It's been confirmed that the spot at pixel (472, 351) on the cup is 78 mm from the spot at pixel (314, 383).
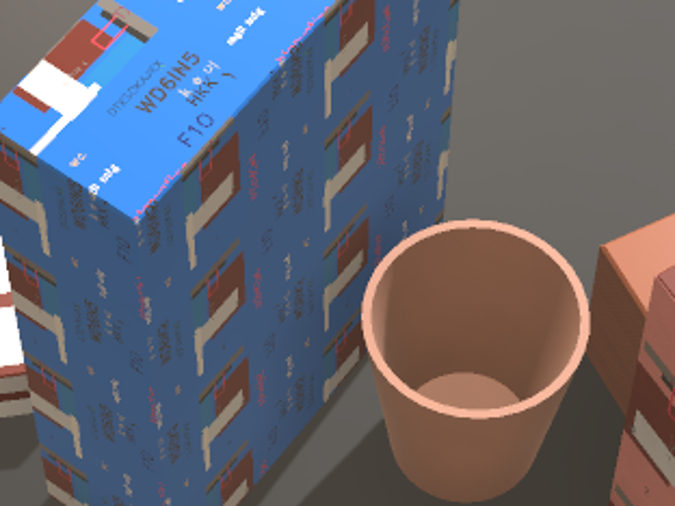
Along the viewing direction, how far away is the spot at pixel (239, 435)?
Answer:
1286 mm
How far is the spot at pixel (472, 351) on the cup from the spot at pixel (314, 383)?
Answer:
78 mm
